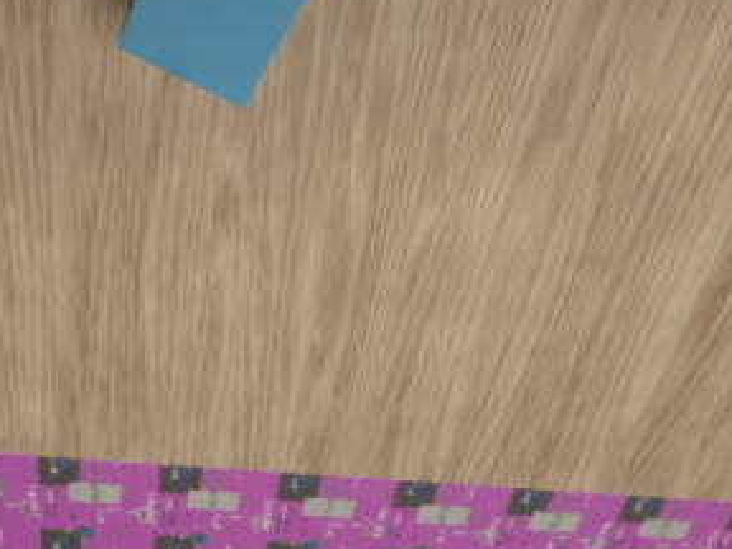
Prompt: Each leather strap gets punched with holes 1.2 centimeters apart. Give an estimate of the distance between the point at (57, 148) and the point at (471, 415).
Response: It comes to 27.4 centimeters.

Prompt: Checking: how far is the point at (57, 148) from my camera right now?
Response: That's 38.4 centimeters.

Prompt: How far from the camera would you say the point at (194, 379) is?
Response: About 47 centimeters.

